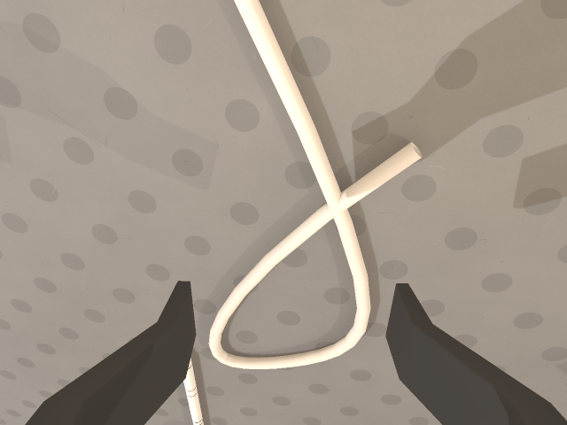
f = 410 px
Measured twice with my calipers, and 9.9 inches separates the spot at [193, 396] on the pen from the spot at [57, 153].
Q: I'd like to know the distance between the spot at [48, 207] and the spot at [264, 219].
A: 5.5 inches
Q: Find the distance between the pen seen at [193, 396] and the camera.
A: 14.7 inches
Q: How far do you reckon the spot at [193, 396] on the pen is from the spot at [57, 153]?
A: 9.9 inches
